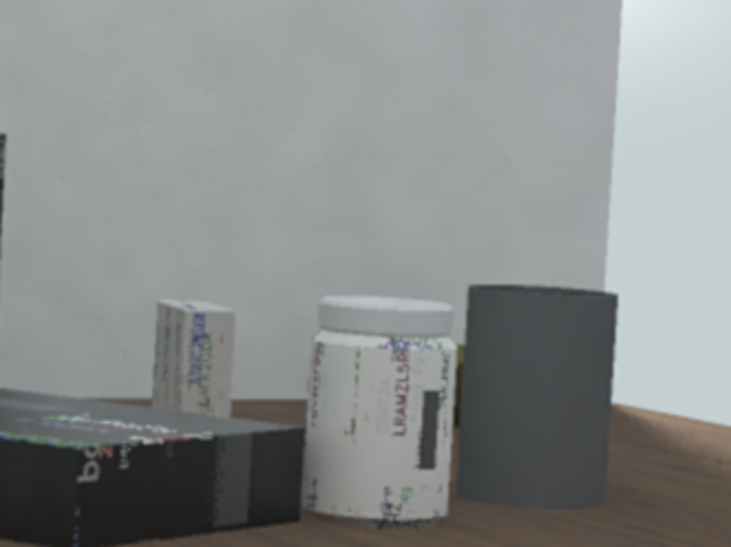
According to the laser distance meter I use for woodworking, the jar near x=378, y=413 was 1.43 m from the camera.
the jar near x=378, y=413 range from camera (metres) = 1.43
